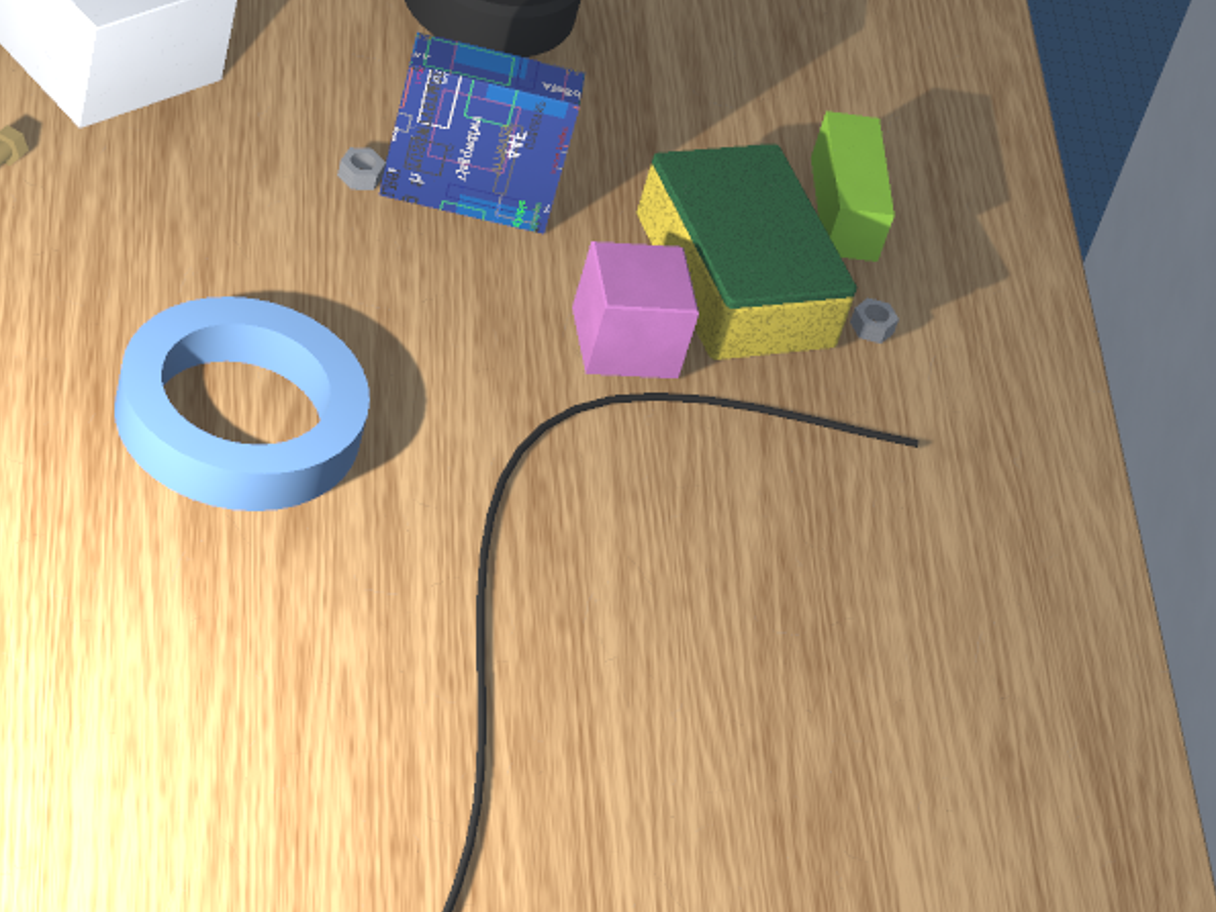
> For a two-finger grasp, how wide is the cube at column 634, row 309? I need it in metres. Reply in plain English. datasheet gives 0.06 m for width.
According to the information above, 0.06 m.
